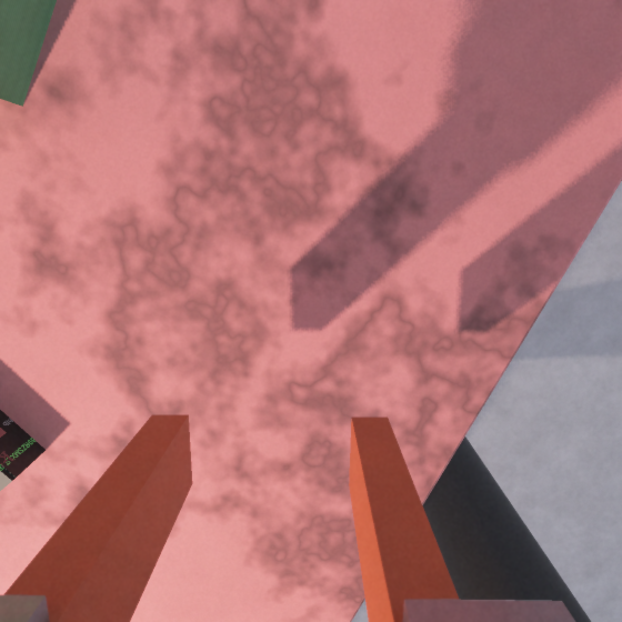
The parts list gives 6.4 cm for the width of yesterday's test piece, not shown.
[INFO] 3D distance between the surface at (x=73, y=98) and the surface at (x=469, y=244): 13 cm.
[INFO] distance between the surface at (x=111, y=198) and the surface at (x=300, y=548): 14.7 cm.
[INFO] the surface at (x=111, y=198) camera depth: 12.8 cm.
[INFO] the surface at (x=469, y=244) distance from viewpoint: 13.2 cm.
